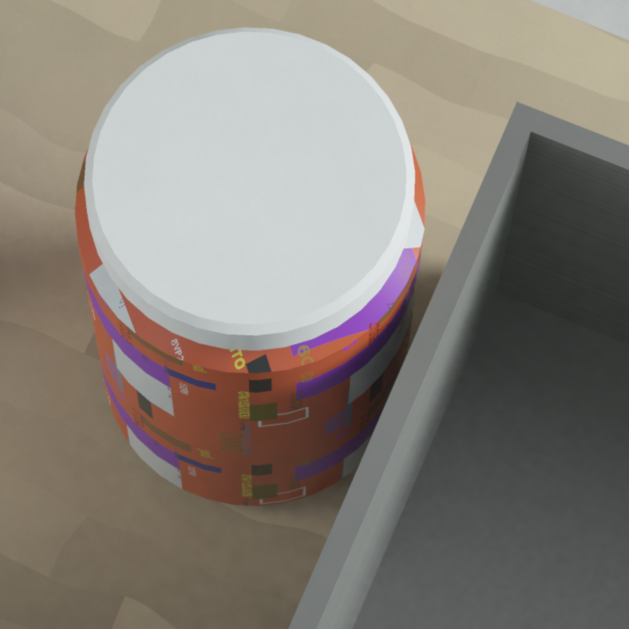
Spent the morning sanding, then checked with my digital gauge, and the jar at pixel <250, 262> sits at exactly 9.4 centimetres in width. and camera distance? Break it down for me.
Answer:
Real size = 9.4 cm (as stated)
Opposite edges: (87, 291), (422, 240)
Size in pixels = sqrt((422 - 87)^2 + (291 - 240)^2) = 339 px
Focal length: about 2920 px
Depth = focal length * real size / size in pixels = 2920 * 9.4 / 339 = 81.0 cm
